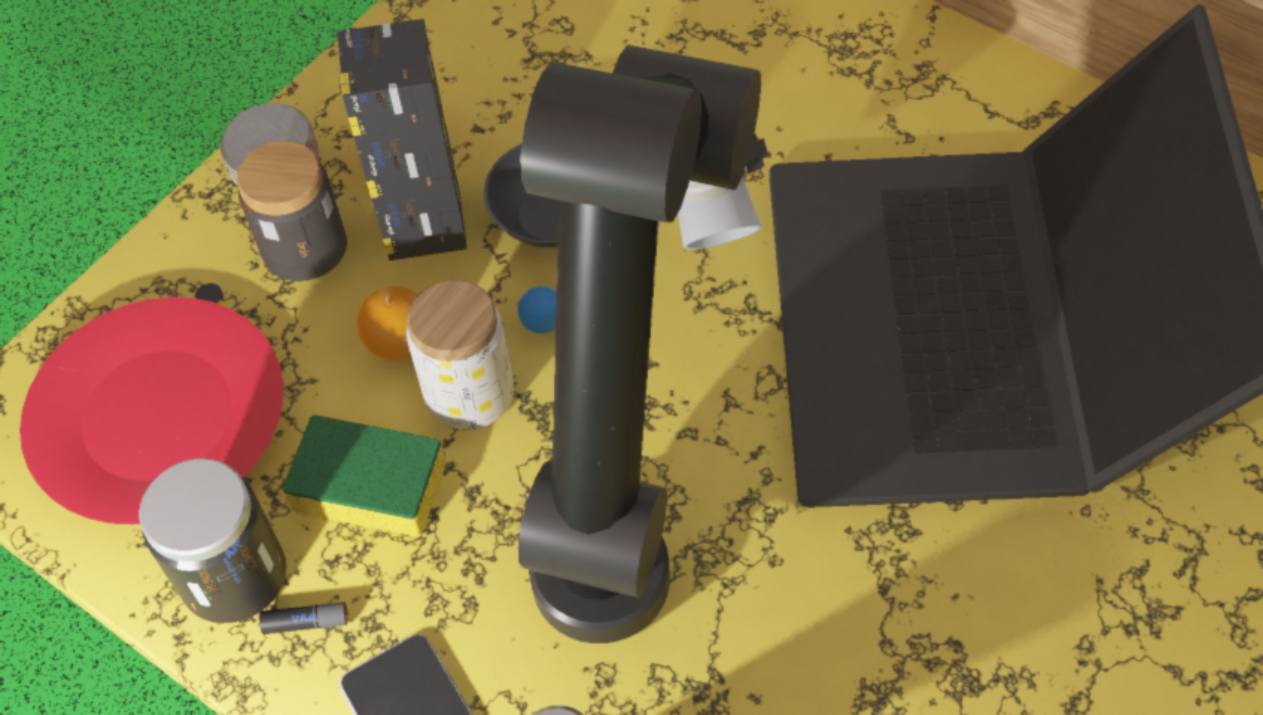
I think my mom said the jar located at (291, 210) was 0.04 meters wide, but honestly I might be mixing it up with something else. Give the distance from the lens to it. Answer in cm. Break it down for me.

Physical size ≈ 7.4 cm
Opposite edges: (249, 224), (334, 196)
Size in the image = √((334 - 249)² + (224 - 196)²) = 89 px
Focal length ≈ 1680 px
Distance from the camera = focal length × physical size / size in the image = 1680 × 7.4 / 89 = 139.7 cm
